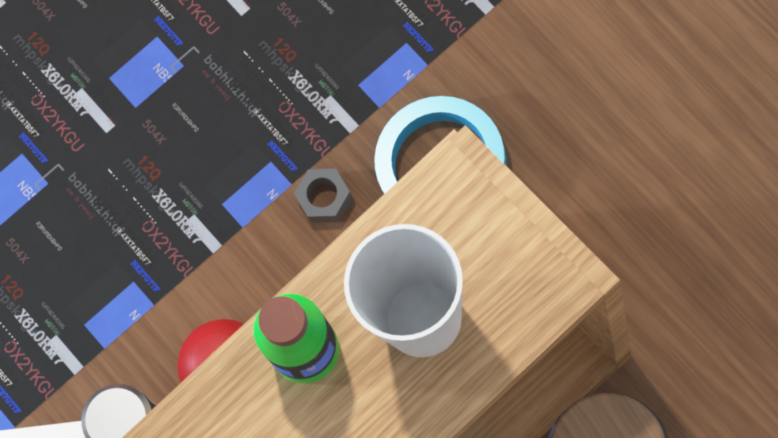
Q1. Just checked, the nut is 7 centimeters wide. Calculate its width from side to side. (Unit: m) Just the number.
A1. 0.07

